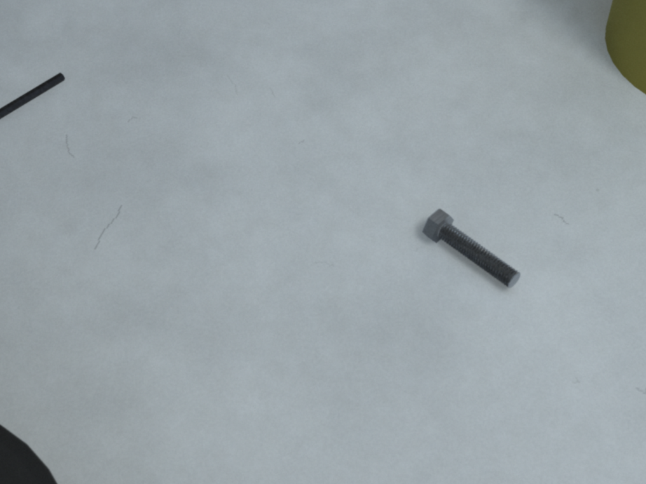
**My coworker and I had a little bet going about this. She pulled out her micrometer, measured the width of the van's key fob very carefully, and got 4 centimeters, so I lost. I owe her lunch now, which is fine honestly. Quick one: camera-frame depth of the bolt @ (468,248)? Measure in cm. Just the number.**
30

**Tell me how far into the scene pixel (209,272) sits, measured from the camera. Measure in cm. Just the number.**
31

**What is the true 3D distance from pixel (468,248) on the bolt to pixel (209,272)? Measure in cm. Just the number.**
8

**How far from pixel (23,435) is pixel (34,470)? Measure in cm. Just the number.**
5

